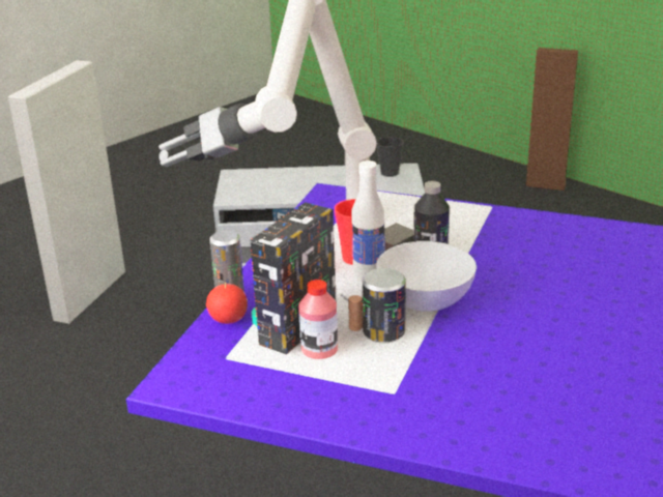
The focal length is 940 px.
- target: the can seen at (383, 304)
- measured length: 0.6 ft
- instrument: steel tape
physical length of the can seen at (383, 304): 0.6 ft
